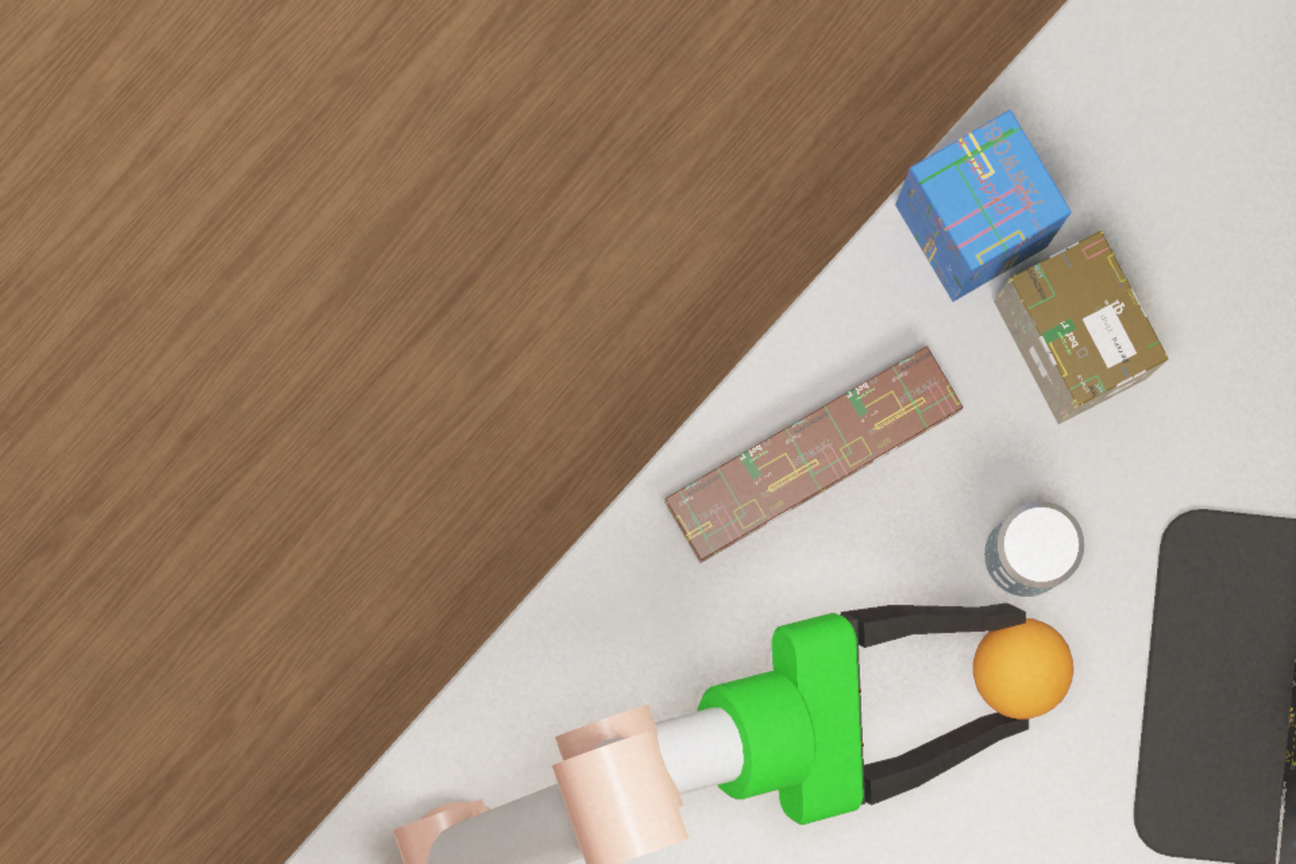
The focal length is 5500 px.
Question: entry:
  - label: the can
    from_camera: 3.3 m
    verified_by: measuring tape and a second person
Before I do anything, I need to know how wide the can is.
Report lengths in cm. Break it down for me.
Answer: Distance from the camera ≈ 330.0 cm (given)
Opposite edges: (1003, 519), (1064, 580)
Size in pixels = sqrt((1064 - 1003)^2 + (580 - 519)^2) = 86 px
Real size = distance from the camera * size in pixels / focal length = 330.0 * 86 / 5500 = 5.2 cm
